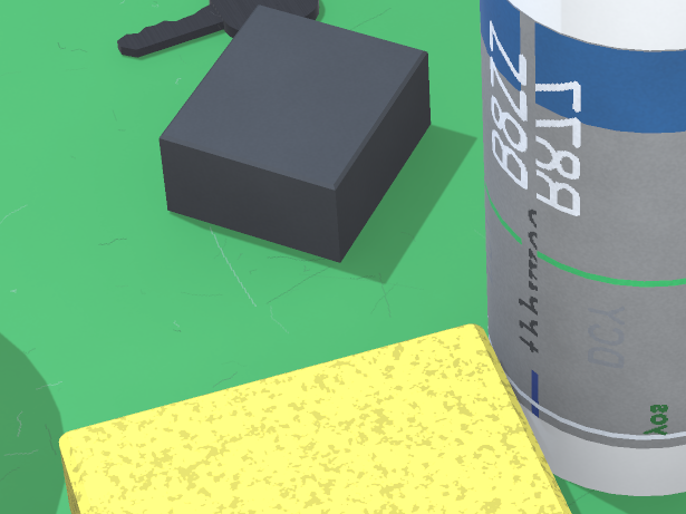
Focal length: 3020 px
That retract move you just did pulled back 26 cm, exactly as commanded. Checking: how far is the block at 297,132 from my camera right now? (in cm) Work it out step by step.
Actual span: about 5.2 cm
Opposite edges: (188, 97), (404, 163)
Span in pixels = sqrt((404 - 188)^2 + (163 - 97)^2) = 226 px
Distance from the camera = focal length * actual span / span in pixels = 3020 * 5.2 / 226 = 69.5 cm
